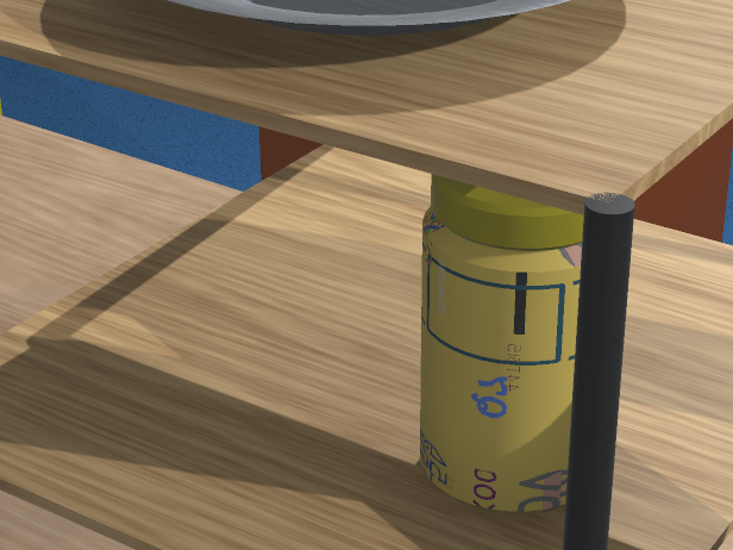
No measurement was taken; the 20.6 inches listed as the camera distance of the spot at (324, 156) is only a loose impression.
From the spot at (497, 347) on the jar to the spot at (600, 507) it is 4.1 inches.
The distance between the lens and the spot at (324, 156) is 32.4 inches.
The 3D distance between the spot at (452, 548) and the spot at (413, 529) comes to 0.6 inches.
